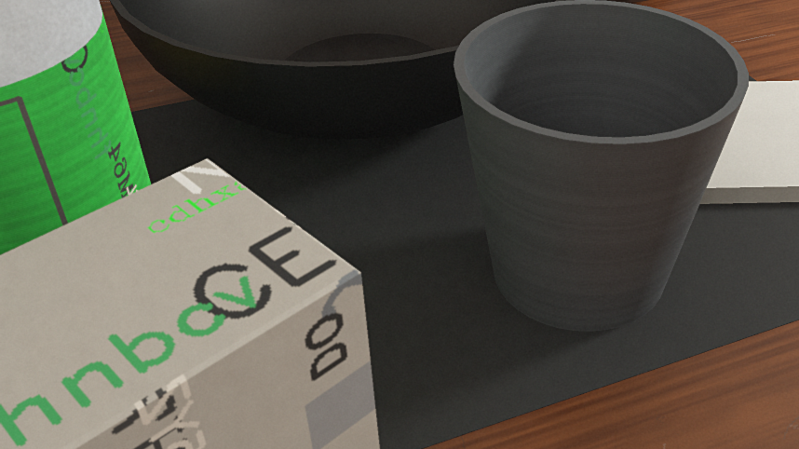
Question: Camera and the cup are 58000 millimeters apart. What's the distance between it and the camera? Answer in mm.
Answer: Roughly 239 millimeters. The 58000 millimeters figure must have the wrong number or unit.

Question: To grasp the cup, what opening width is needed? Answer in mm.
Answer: 75 millimeters

